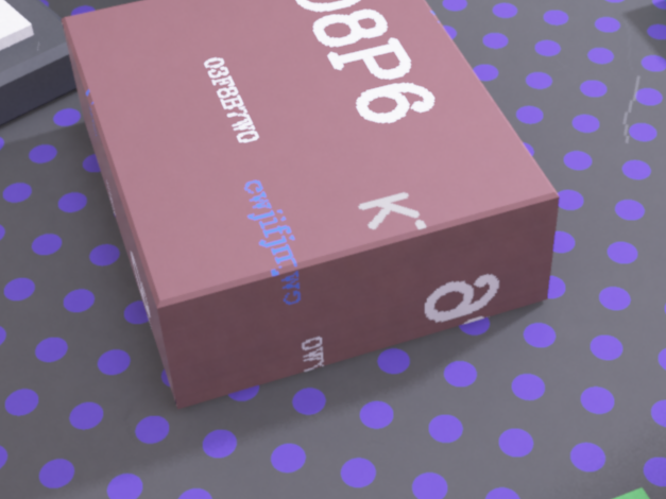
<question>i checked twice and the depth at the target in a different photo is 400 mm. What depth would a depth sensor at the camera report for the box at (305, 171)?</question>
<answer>244 mm.</answer>
